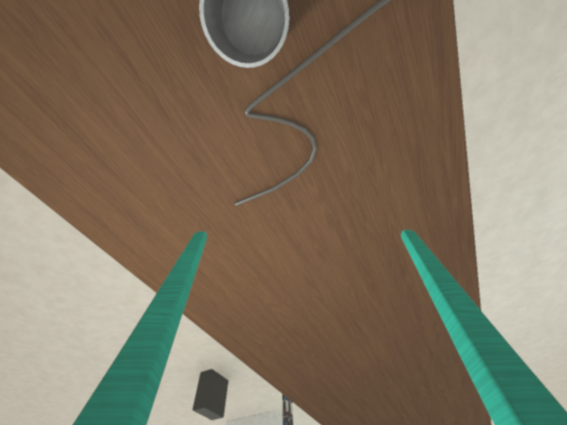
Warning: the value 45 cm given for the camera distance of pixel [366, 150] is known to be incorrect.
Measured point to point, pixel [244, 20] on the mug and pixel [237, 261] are 35.9 cm apart.
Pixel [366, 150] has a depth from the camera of 35.7 cm.
